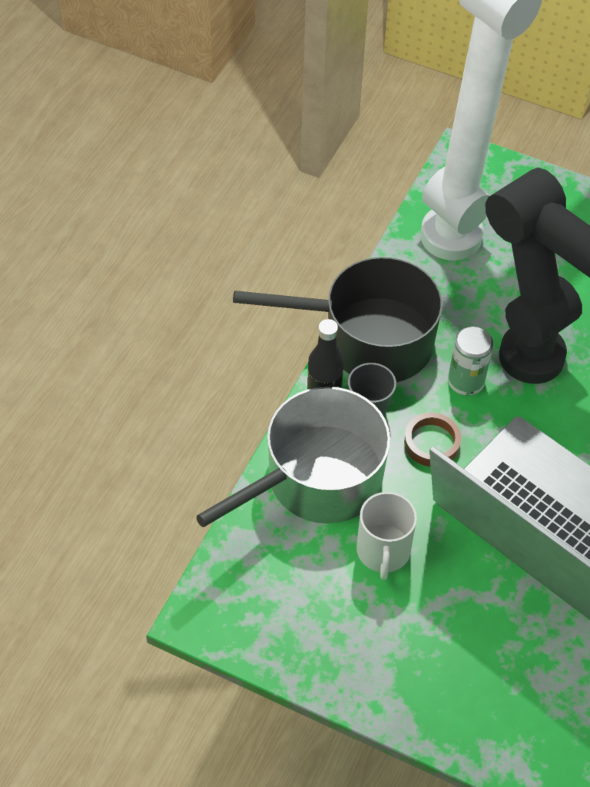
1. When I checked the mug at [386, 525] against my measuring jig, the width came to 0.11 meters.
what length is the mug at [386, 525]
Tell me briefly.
The longest visible dimension of the mug at [386, 525] is 0.17 meters.
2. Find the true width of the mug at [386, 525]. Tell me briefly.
The span of the mug at [386, 525] from edge to edge is 0.11 meters.
